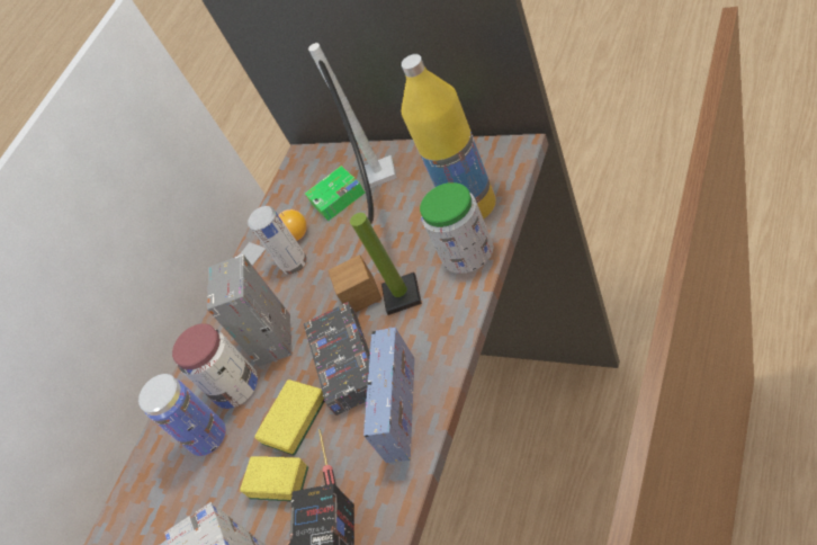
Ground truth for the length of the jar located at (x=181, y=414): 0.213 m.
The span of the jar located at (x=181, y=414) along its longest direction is 0.213 m.
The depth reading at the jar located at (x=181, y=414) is 1.72 m.
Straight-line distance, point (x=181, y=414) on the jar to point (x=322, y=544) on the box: 0.444 m.
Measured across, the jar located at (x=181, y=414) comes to 0.094 m.
